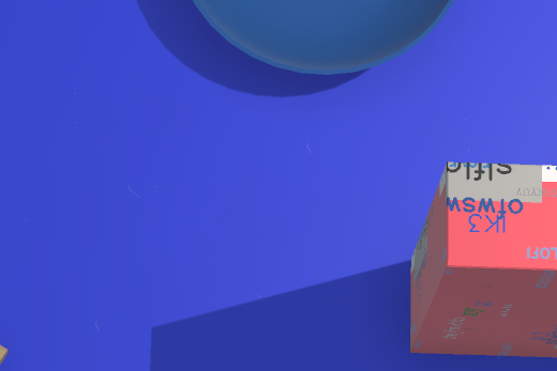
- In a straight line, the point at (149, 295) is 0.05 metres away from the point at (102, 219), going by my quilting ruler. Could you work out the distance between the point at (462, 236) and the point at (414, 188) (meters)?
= 0.2
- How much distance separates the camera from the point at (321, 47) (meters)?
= 1.52
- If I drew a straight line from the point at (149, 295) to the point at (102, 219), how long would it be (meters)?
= 0.05
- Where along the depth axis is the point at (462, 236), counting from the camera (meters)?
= 1.31
